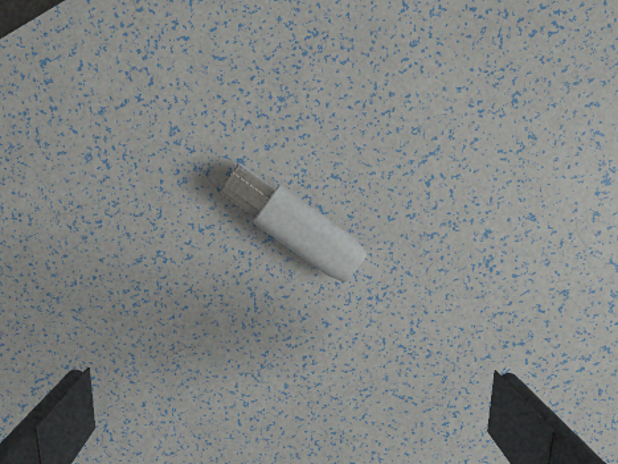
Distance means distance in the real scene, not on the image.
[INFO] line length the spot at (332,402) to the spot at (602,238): 11.4 centimetres
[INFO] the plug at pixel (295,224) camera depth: 14.8 centimetres
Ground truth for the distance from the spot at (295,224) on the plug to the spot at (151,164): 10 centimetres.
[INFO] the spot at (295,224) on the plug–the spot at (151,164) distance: 10 centimetres
